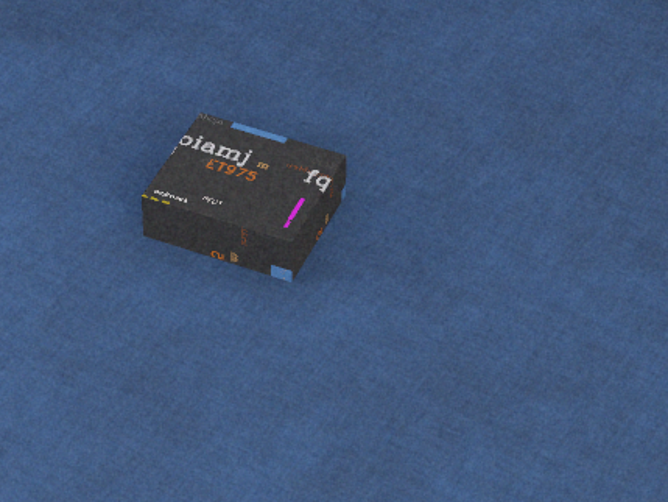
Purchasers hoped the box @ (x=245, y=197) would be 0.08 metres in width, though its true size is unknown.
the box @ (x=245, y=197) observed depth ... 1.27 metres
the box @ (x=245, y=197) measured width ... 0.09 metres
